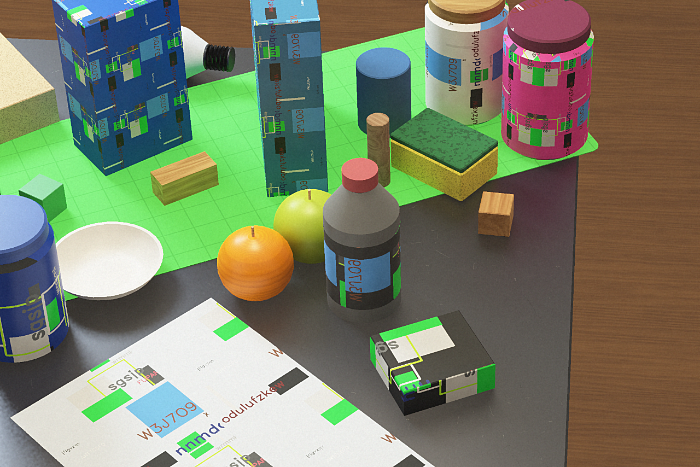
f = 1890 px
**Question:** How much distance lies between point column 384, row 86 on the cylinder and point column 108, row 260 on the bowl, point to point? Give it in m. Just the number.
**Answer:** 0.31

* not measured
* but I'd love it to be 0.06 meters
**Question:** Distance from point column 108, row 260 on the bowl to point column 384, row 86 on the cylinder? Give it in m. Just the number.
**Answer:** 0.31

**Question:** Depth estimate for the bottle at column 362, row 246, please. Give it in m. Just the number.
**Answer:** 1.56

